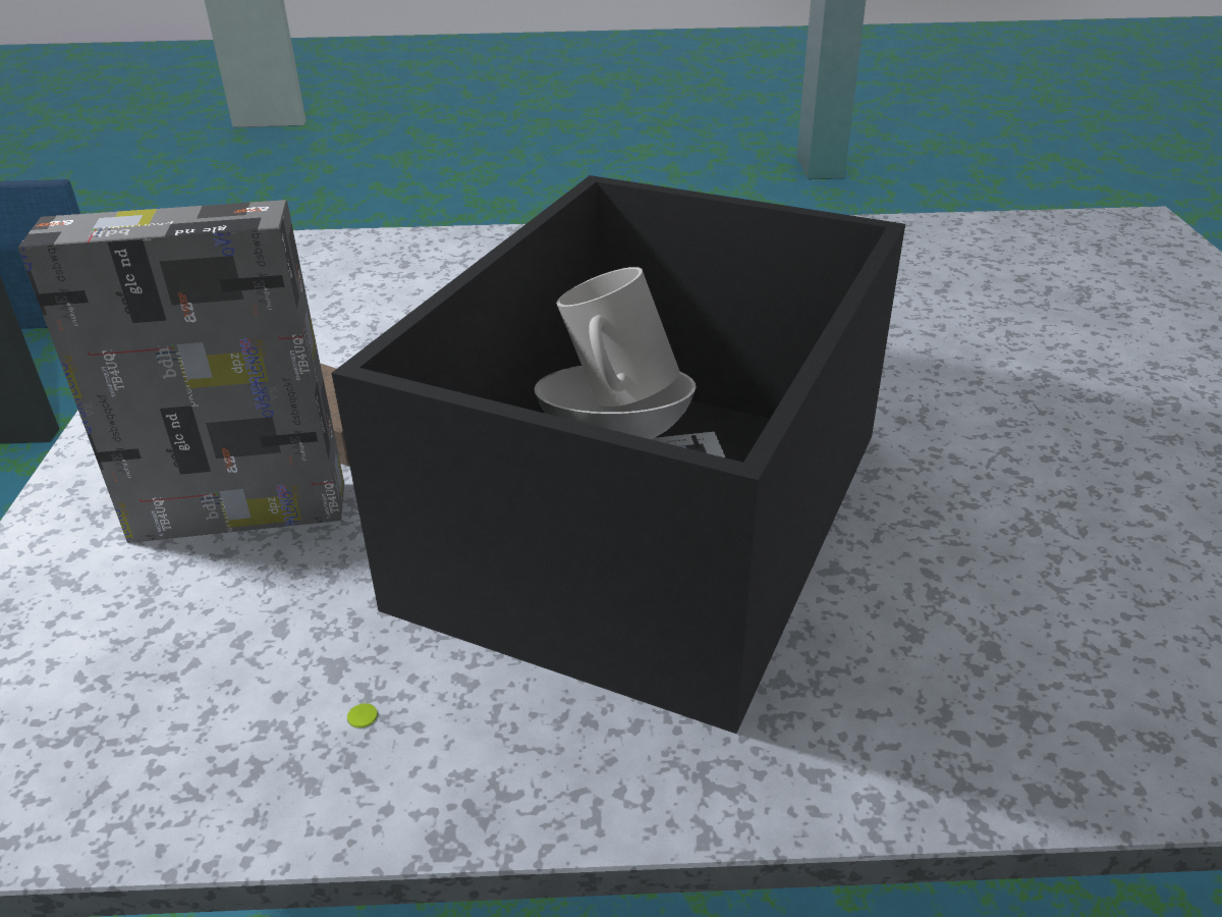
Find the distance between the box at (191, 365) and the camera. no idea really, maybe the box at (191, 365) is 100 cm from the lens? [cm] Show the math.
Physical size ≈ 28.0 cm
Opposite edges: (149, 208), (215, 533)
Apparent size = sqrt((215 - 149)^2 + (533 - 208)^2) = 332 px
Focal length ≈ 1040 px
Distance from the camera = focal length * physical size / apparent size = 1040 * 28.0 / 332 = 87.7 cm
